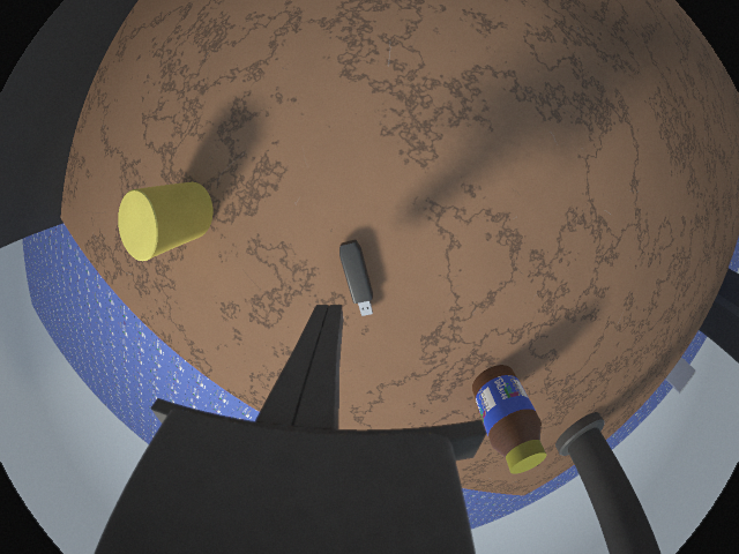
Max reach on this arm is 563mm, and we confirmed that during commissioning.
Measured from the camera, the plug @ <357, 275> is 169mm away.
